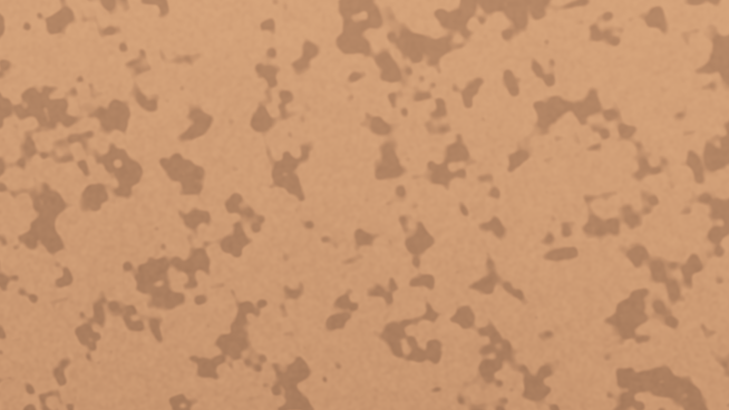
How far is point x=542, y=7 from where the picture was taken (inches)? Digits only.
6.1
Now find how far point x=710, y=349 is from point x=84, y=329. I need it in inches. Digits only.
2.1
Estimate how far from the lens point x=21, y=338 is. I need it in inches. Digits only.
6.8
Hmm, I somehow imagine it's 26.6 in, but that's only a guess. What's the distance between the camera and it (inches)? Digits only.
6.8
